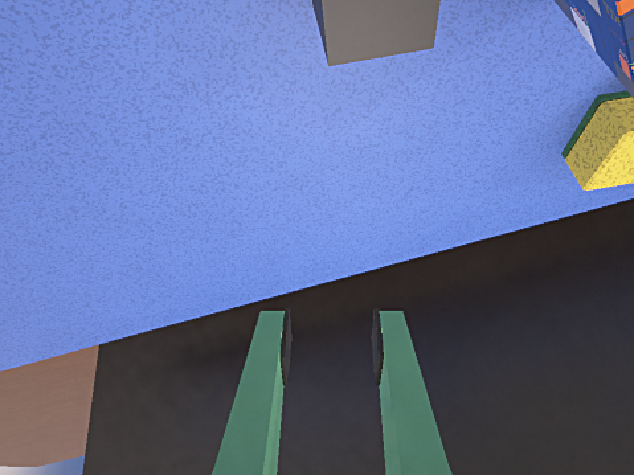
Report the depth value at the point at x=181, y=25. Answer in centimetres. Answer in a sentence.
The camera sees the point at x=181, y=25 at a depth of 20.8 cm.
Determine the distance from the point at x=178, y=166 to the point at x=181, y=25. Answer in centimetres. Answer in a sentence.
The direct distance between the point at x=178, y=166 and the point at x=181, y=25 works out to 10.5 cm.
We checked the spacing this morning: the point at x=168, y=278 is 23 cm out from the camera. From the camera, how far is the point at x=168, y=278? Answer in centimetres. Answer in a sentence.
The z-distance from the camera to the point at x=168, y=278 is 23 cm.
